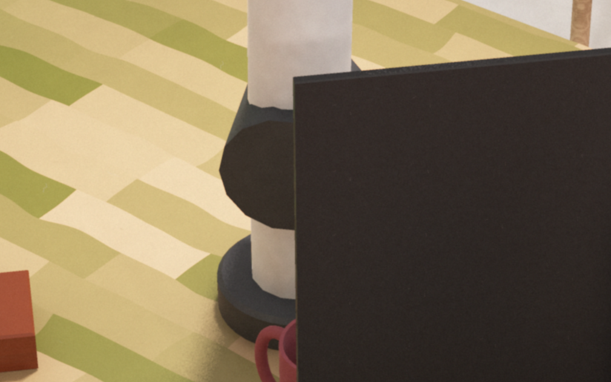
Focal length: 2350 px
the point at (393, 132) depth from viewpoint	5 feet
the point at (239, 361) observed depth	6.2 feet
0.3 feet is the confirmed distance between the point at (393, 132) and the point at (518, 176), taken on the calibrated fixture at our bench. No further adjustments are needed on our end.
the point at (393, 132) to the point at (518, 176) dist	0.3 feet
